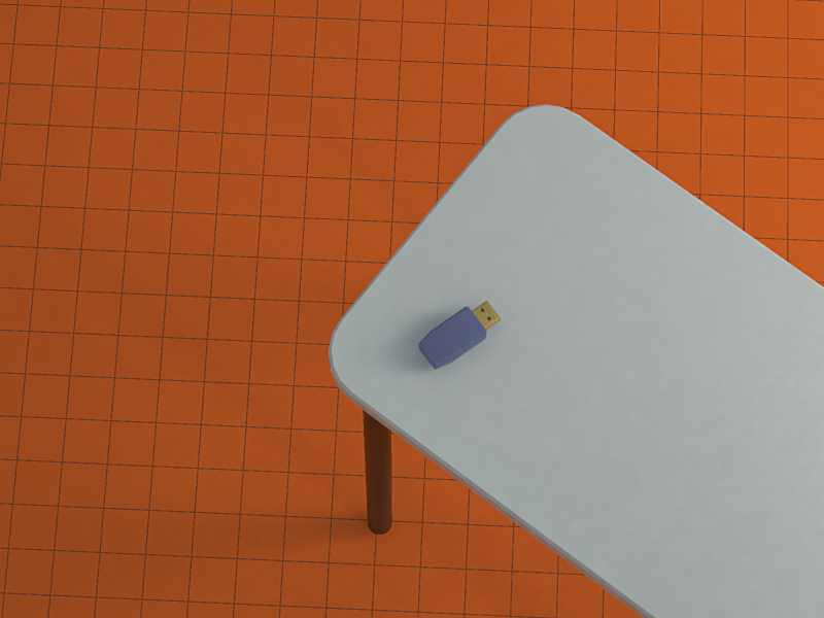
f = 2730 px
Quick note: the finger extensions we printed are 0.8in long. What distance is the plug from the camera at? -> approximately 35.8in
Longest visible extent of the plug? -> approximately 1.1in
